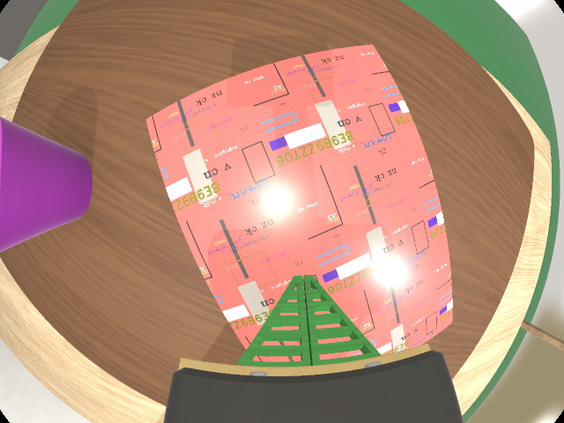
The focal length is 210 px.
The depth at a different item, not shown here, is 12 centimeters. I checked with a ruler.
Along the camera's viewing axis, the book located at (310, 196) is 10.8 centimeters out.
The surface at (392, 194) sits 11 centimeters from the camera.
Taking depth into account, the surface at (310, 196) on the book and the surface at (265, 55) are 9.3 centimeters apart.
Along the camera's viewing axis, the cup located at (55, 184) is 7.1 centimeters out.
